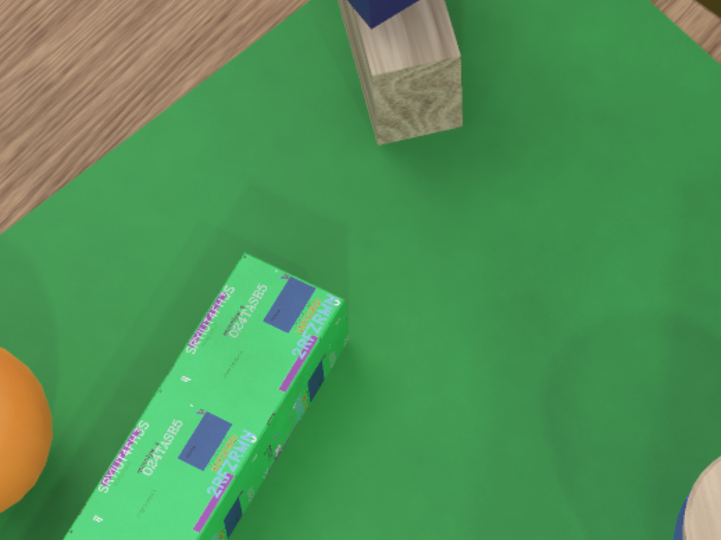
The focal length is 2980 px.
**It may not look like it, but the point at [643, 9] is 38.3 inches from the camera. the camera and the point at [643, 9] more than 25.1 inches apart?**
Yep

